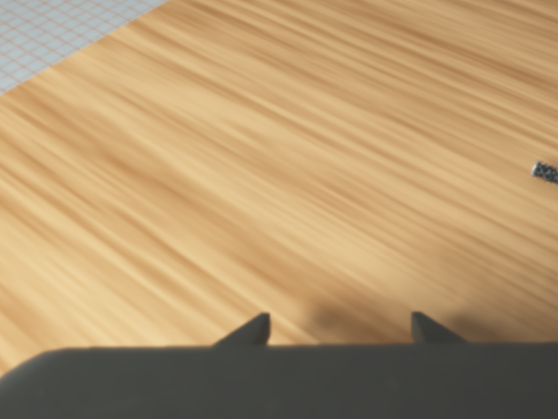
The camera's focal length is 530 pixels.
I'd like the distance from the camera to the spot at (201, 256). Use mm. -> 201 mm
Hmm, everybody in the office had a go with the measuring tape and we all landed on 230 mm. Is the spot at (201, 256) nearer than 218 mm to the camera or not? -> Nope
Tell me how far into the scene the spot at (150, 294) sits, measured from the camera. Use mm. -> 221 mm
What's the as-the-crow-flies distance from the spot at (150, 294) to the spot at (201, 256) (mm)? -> 25 mm
